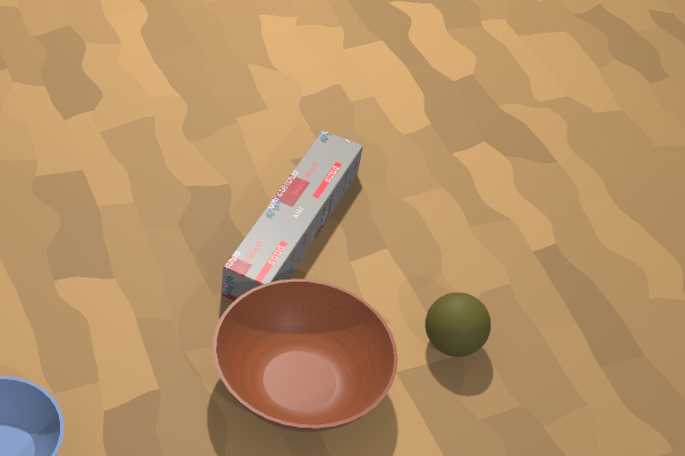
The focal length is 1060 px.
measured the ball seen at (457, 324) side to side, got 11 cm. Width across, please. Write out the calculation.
Physical size = 11.0 cm (your figure)
So the width is 11.0 cm.
